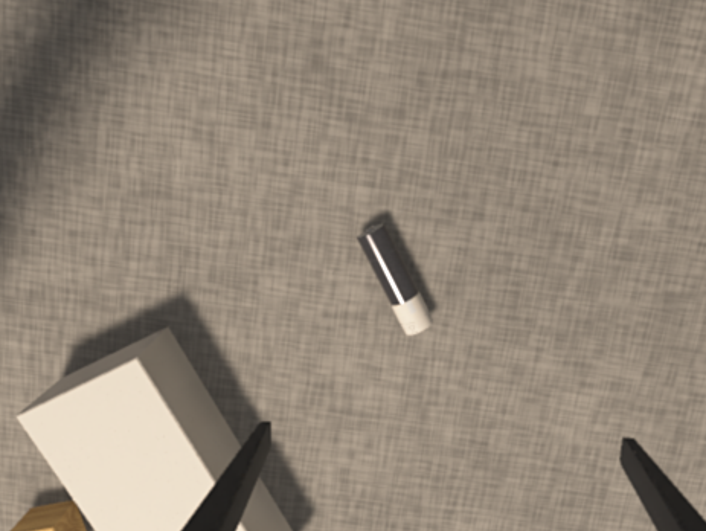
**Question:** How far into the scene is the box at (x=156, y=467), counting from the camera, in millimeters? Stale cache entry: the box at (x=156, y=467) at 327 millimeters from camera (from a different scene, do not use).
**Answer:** Approximately 379 millimeters.

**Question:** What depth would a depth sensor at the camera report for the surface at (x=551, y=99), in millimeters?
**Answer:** Approximately 367 millimeters.

